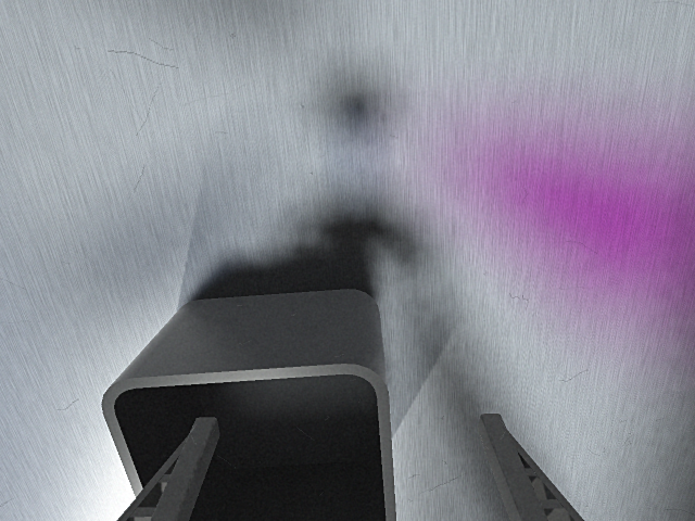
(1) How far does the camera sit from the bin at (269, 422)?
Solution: 214 millimetres.
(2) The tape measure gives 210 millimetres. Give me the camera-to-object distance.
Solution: 210 millimetres.
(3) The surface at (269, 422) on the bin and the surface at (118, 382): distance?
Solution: 95 millimetres.
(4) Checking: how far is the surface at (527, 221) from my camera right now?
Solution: 171 millimetres.
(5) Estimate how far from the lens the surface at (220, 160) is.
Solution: 165 millimetres.
